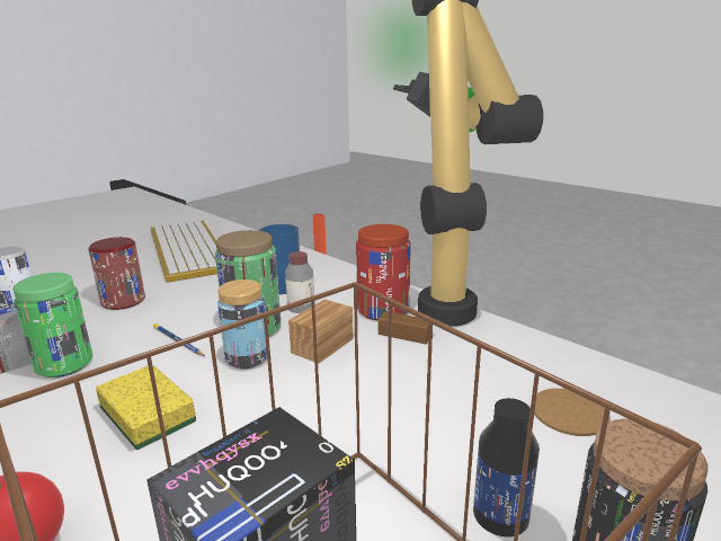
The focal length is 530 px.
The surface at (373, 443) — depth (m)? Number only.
0.58
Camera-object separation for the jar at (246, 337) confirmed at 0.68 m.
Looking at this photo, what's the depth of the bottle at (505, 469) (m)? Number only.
0.425
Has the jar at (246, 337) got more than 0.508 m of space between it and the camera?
yes
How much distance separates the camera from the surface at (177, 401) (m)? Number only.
0.587
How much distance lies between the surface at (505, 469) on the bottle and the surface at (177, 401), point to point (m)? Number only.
0.361
